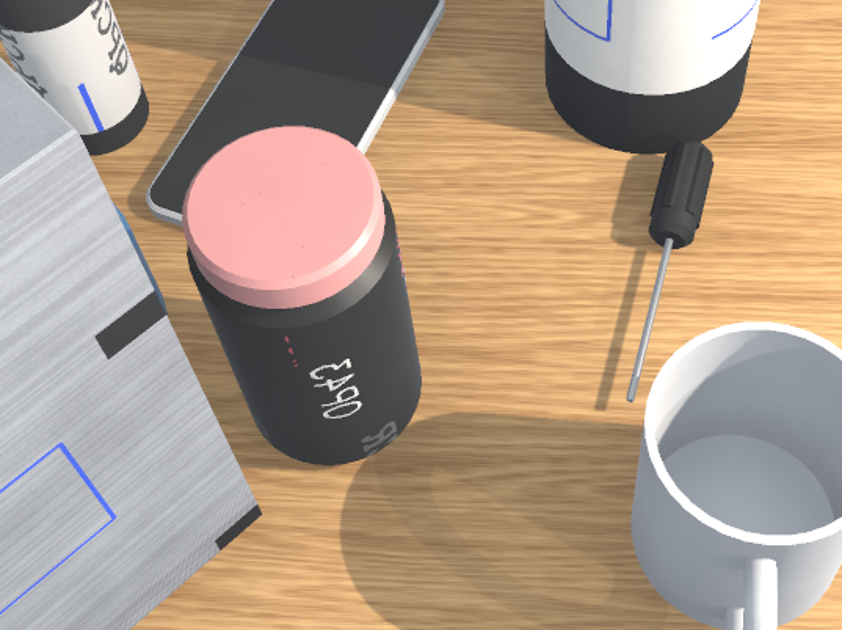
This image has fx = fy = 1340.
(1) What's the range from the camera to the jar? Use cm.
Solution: about 39.9 centimeters
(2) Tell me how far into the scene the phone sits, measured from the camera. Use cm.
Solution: about 59.6 centimeters
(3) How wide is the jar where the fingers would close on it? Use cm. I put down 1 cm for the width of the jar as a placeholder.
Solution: about 6.4 centimeters
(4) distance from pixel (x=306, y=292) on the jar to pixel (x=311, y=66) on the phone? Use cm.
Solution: about 22.1 centimeters
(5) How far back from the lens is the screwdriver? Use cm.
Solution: about 53.3 centimeters
